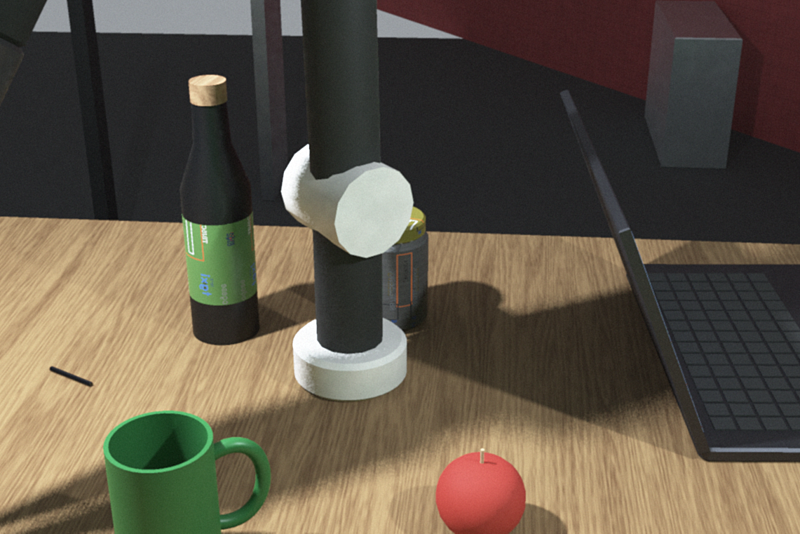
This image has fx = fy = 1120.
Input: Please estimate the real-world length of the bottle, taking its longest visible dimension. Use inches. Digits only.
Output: 9.3
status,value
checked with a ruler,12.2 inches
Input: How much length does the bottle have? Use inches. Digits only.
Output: 12.2
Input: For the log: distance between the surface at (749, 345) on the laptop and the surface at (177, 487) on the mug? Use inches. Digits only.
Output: 27.1
